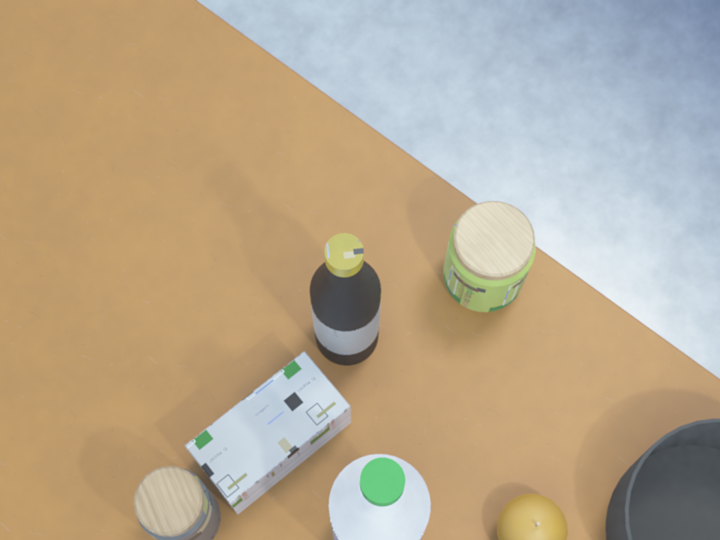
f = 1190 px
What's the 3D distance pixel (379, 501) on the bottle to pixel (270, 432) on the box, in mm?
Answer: 263 millimeters
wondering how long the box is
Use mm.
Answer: 132 millimeters
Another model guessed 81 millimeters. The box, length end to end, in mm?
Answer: 132 millimeters
